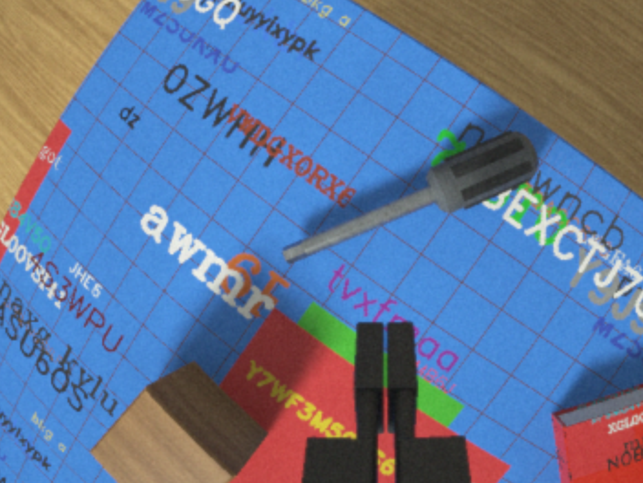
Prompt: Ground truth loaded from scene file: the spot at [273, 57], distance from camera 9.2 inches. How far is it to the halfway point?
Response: 4.6 inches

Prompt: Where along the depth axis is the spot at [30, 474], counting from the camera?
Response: Approx. 10.4 inches

